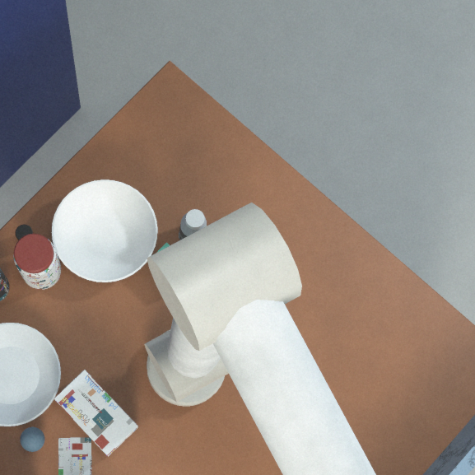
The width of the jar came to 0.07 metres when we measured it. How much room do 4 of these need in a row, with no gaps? It works out to 0.28 metres.
